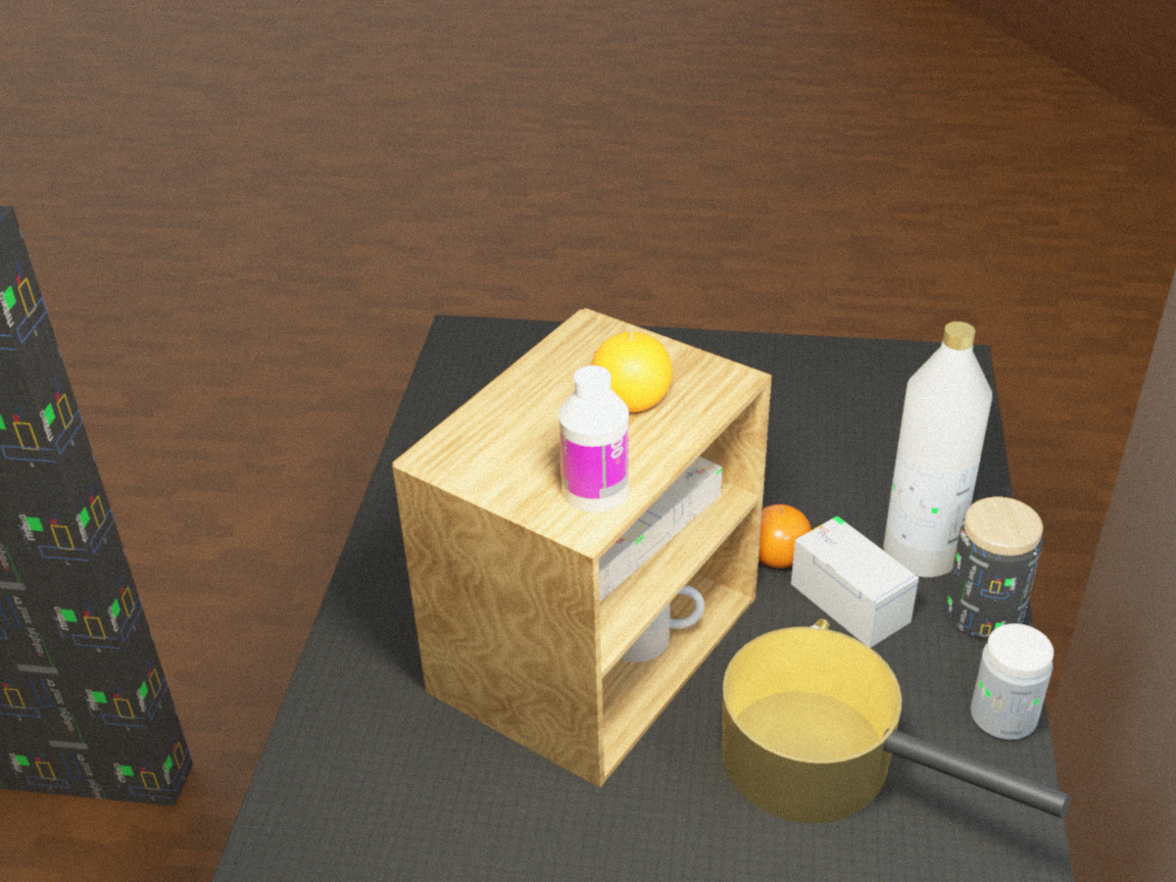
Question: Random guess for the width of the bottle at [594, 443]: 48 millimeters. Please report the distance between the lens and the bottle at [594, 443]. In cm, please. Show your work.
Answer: True size ≈ 5.8 cm
Opposite edges: (560, 440), (627, 438)
Size in the image = √((627 - 560)² + (440 - 438)²) = 67 px
Focal length ≈ 1380 px
Distance from the camera = focal length · true size / size in the image = 1380 · 5.8 / 67 = 119.5 cm
